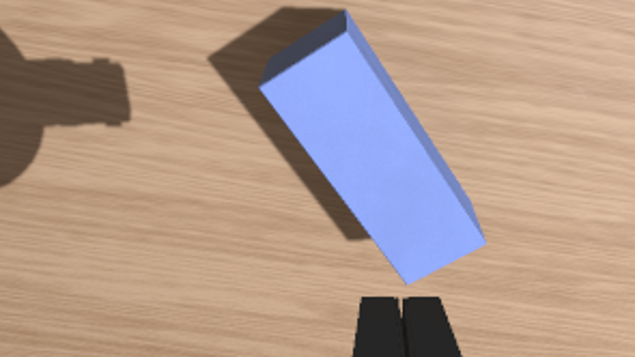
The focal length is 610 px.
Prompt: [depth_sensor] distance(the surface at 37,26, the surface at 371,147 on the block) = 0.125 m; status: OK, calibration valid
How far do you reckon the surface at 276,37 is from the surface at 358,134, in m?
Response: ~0.049 m

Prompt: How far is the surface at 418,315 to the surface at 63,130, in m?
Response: ~0.181 m

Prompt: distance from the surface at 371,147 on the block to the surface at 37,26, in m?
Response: 0.125 m

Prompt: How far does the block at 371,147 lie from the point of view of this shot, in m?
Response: ~0.2 m

